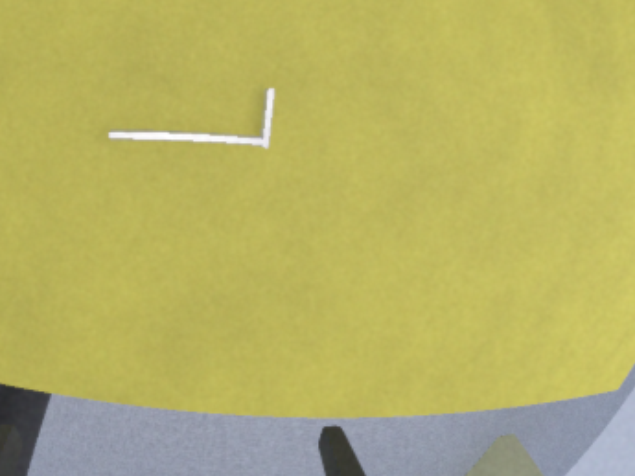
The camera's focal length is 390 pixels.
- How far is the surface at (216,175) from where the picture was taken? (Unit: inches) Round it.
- 7 inches, roughly.
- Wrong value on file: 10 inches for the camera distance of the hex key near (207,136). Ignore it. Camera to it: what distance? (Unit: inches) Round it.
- Roughly 6 inches from the viewpoint.
